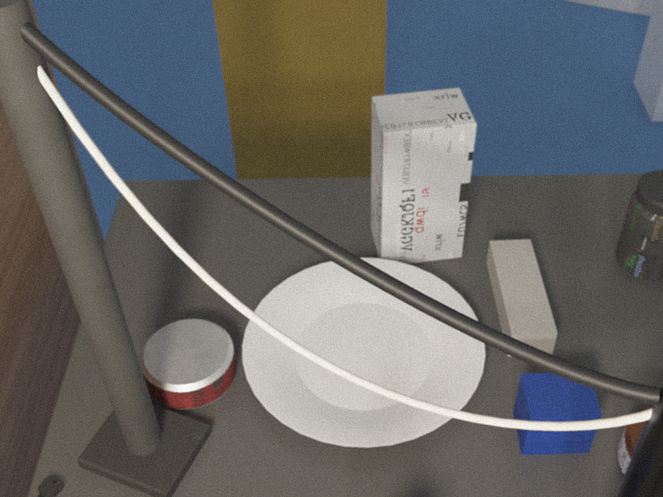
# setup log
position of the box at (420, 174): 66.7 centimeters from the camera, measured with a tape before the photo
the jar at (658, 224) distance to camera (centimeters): 66.6
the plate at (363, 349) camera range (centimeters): 66.4
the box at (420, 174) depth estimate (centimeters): 66.7
